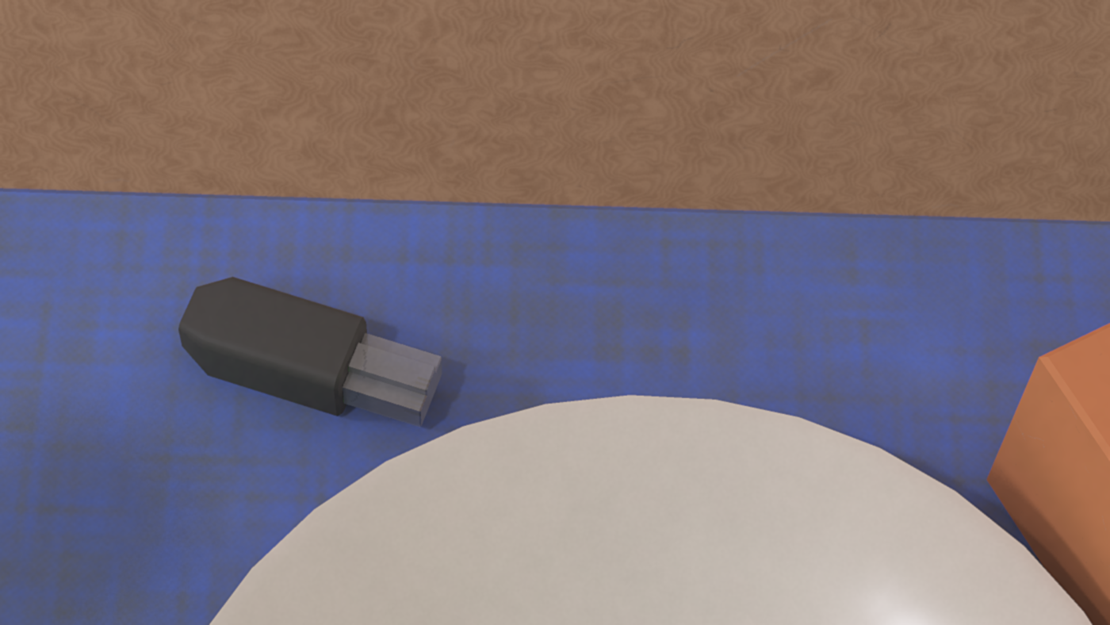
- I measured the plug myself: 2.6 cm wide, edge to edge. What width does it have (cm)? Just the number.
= 2.6
